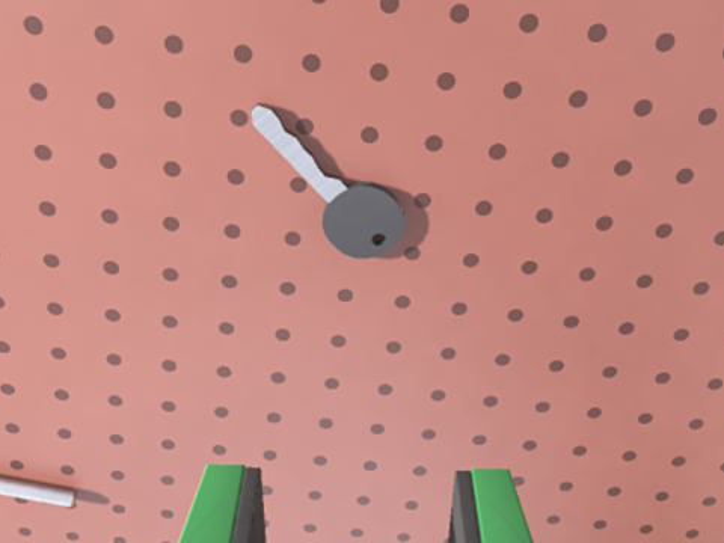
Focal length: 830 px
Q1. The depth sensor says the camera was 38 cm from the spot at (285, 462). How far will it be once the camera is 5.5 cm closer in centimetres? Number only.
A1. 32.5

